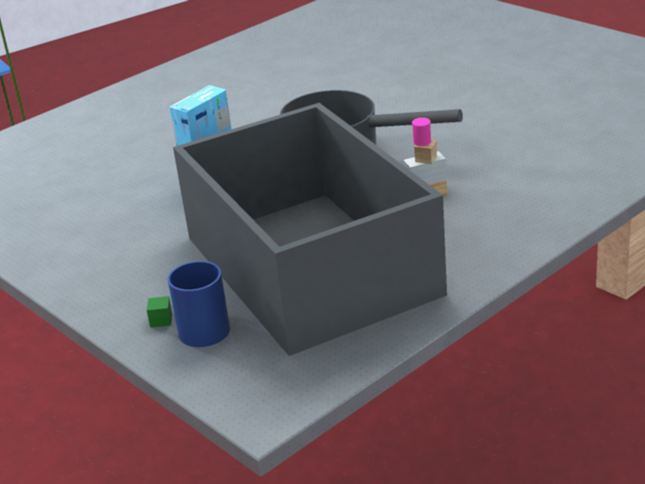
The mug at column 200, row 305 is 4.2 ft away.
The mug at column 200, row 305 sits 4.2 ft from the camera.
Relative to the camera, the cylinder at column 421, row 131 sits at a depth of 4.9 ft.
